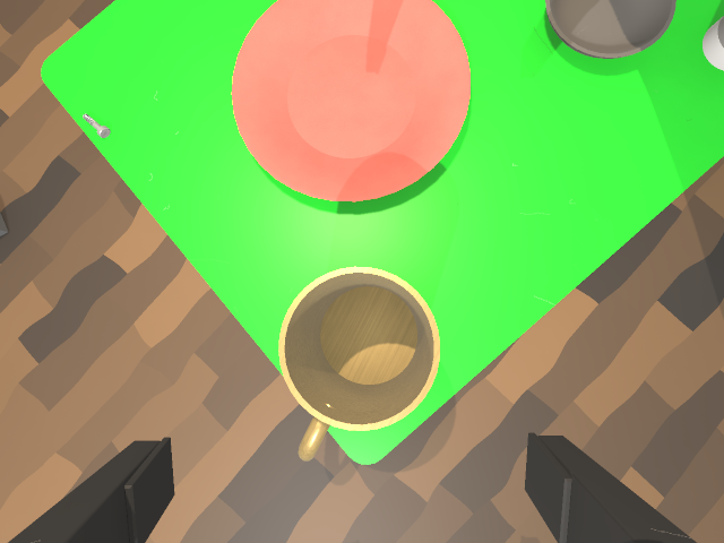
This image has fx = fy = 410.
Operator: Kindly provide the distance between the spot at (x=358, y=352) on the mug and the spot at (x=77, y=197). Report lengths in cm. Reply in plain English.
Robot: As the crow flies, the spot at (x=358, y=352) on the mug to the spot at (x=77, y=197) is 26.4 cm.
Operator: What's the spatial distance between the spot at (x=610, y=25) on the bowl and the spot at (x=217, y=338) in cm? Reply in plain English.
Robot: The direct distance between the spot at (x=610, y=25) on the bowl and the spot at (x=217, y=338) works out to 39.2 cm.
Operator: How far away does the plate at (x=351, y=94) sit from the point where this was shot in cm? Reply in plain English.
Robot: Along the camera's viewing axis, the plate at (x=351, y=94) is 32.8 cm out.
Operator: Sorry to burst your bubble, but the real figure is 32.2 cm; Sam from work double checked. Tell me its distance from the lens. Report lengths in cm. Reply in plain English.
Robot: Along the camera's viewing axis, the plate at (x=351, y=94) is 32.2 cm out.
